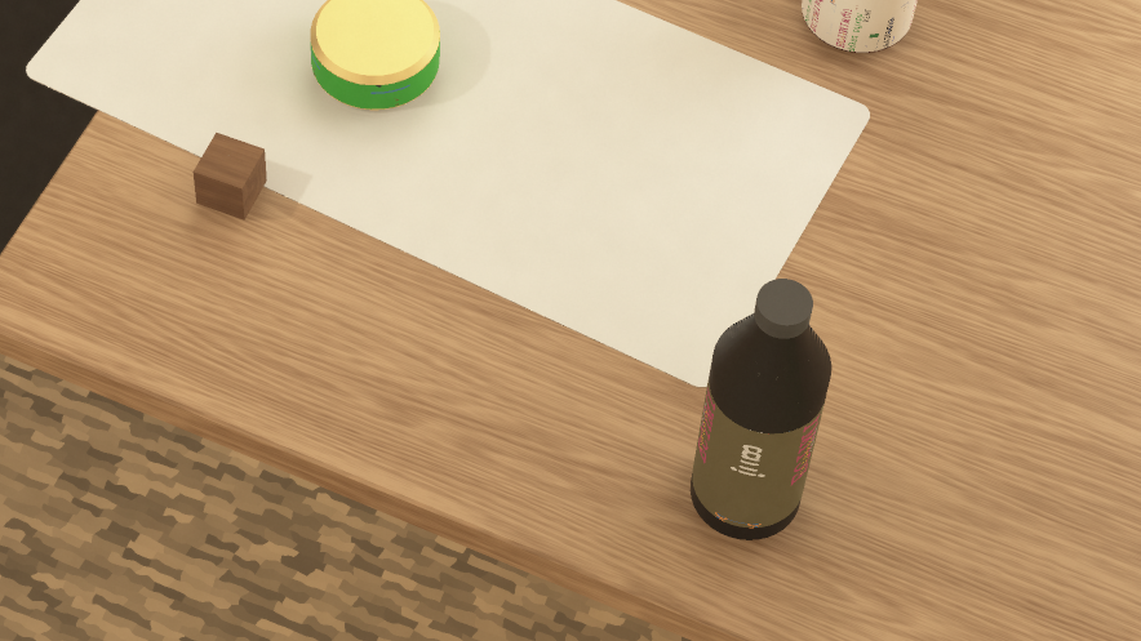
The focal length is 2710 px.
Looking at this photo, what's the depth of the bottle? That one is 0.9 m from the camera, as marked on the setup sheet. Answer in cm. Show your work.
Depth = 90.0 cm (from the question)
No estimate is needed, so the answer is 90.0 cm.
